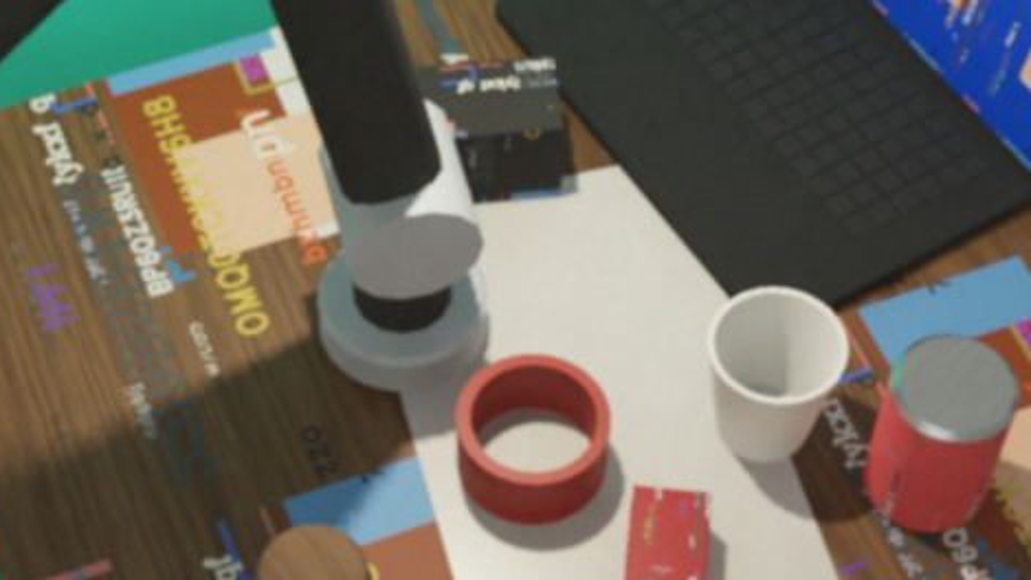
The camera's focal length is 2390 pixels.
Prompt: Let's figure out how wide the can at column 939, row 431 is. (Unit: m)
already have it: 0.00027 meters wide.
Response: It looks closer to 0.07 meters, so I'd double-check that 0.00027 meters.

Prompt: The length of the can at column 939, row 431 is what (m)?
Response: 0.12 meters.

